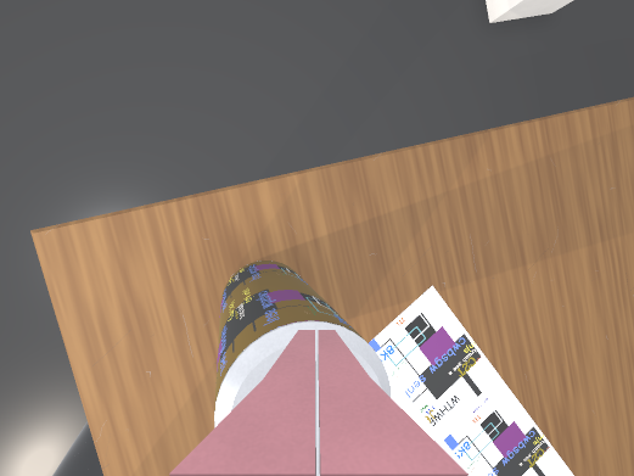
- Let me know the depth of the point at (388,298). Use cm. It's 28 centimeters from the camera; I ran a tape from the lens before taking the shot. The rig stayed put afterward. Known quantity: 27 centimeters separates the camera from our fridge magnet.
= 28
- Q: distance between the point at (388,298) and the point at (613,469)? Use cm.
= 25.8
